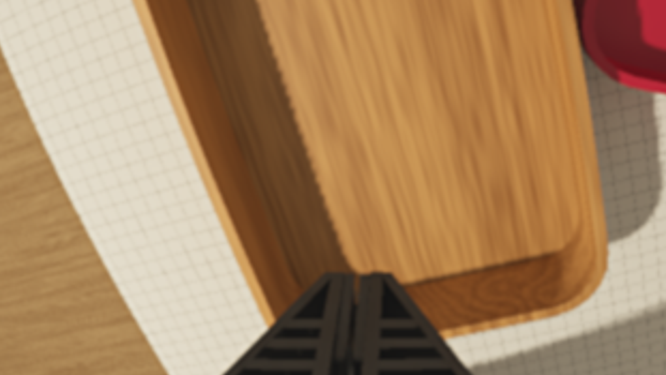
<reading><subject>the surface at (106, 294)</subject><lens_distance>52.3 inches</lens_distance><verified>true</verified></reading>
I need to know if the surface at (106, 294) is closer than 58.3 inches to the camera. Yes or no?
Yes
